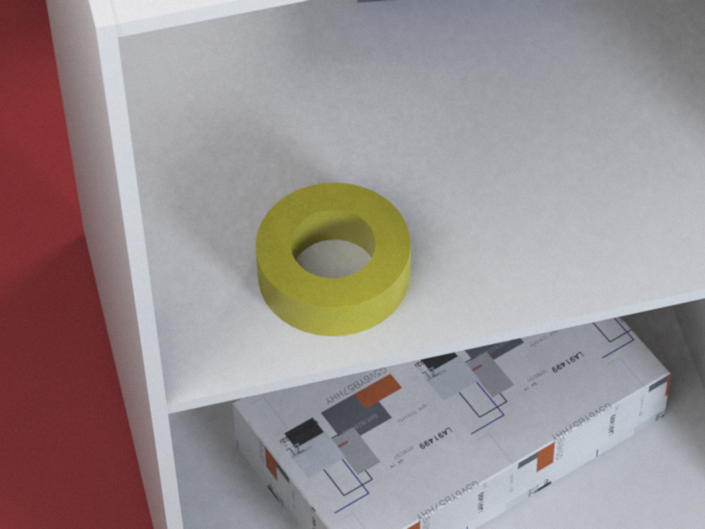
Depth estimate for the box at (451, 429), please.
115.1 cm

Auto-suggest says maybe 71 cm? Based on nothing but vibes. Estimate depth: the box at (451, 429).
115.1 cm

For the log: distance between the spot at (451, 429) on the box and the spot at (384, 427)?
3 cm

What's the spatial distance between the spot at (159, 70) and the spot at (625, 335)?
26.6 cm

